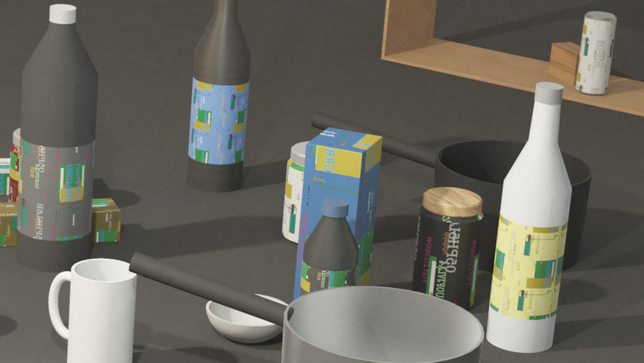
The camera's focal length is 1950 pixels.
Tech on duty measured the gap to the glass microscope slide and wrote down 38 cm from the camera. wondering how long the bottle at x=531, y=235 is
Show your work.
Distance from the camera ≈ 216.7 cm
Opposite edges: (518, 352), (550, 82)
Apparent span = √((550 − 518)² + (352 − 82)²) = 272 px
True span = distance from the camera × apparent span / focal length = 216.7 × 272 / 1950 = 30.2 cm
